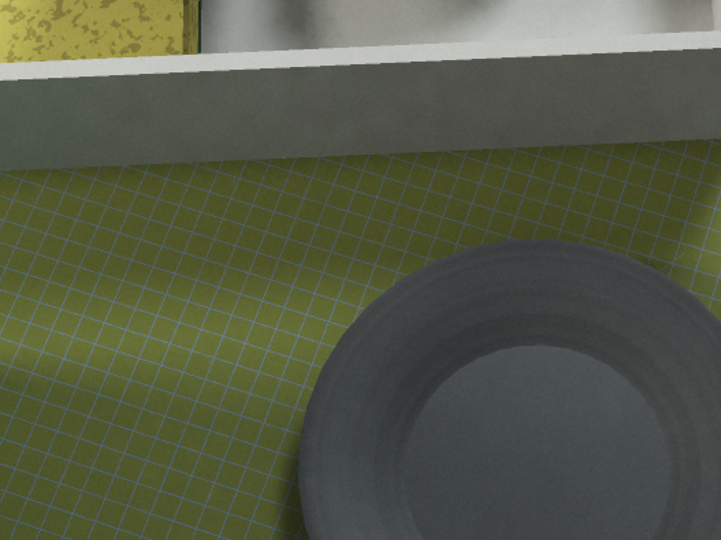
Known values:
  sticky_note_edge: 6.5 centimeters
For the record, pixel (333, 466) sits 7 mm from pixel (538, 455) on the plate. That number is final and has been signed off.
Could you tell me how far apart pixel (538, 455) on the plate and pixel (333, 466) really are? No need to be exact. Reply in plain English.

That 7 mm doesn't fit this picture. I'd estimate 7 centimeters.

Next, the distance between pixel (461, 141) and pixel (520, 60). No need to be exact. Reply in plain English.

They're about 7 centimeters apart.

